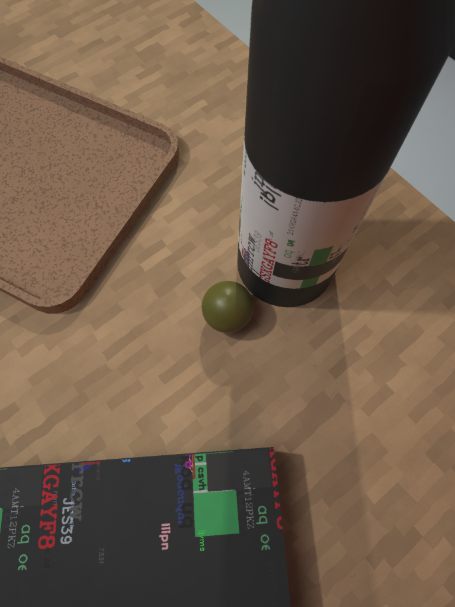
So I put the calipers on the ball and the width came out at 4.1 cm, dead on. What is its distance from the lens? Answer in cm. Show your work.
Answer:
Physical size ≈ 4.1 cm (as stated)
Edge pixels: (209, 324), (245, 288)
Size in the image = √((245 − 209)² + (324 − 288)²) = 51 px
Focal length ≈ 440 px
Distance = focal length × physical size ÷ size in the image = 440 × 4.1 ÷ 51 = 35.4 cm
